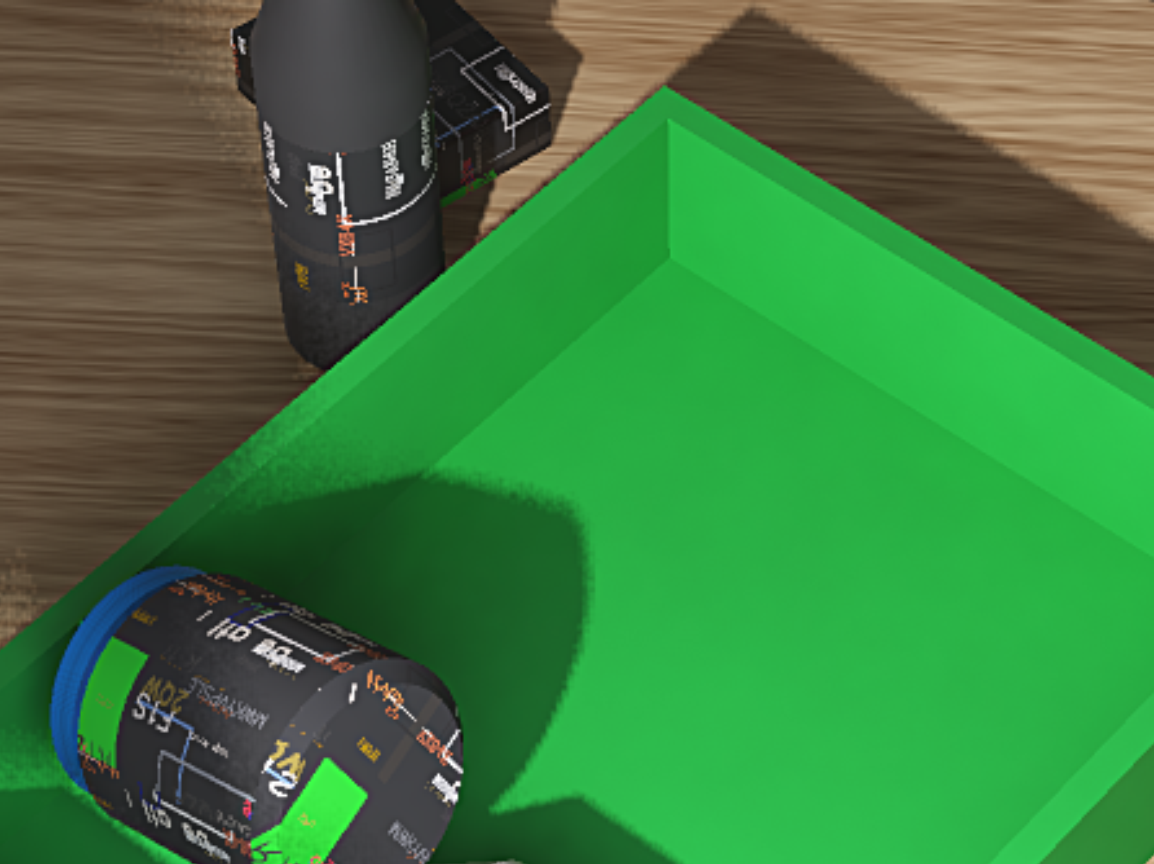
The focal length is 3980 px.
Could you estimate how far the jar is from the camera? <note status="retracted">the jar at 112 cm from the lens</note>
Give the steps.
Real size: about 8.3 cm
Opposite edges: (195, 861), (317, 616)
Apparent size = sqrt((317 - 195)^2 + (861 - 616)^2) = 274 px
Depth = focal length * real size / apparent size = 3980 * 8.3 / 274 = 120.6 cm
